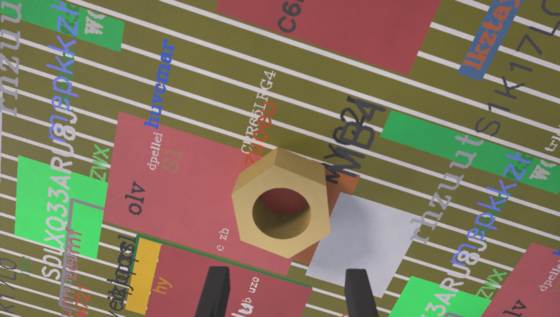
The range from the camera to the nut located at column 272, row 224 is 0.175 metres.
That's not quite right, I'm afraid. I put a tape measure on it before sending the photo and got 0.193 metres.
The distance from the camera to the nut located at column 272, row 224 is 0.193 metres.
